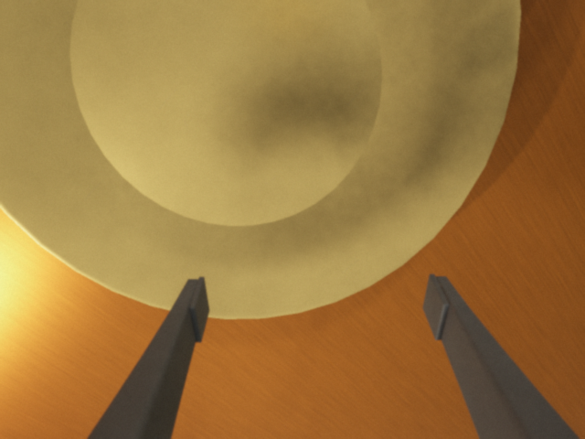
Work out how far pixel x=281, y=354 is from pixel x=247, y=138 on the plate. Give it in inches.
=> 6.5 inches.
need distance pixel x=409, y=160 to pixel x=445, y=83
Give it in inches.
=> 1.6 inches.
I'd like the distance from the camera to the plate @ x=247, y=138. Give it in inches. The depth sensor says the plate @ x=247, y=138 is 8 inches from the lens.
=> 8 inches.
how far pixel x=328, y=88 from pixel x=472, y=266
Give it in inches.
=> 5.7 inches.
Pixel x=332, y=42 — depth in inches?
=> 7.2 inches.
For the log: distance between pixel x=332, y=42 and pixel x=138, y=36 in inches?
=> 3.5 inches.
